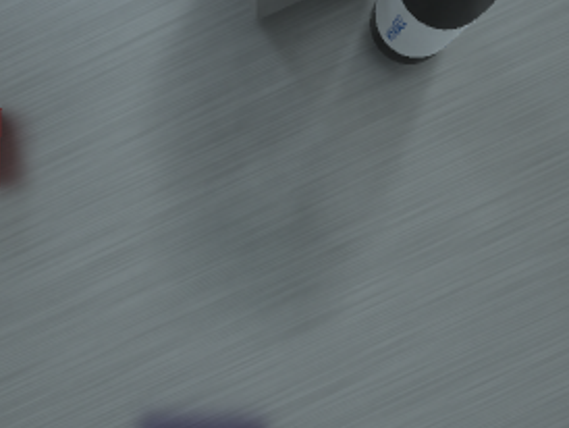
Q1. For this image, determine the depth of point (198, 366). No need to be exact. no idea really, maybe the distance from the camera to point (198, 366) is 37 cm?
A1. 33 cm from the camera.

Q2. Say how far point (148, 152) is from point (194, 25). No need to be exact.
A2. Estimated: 7 cm.

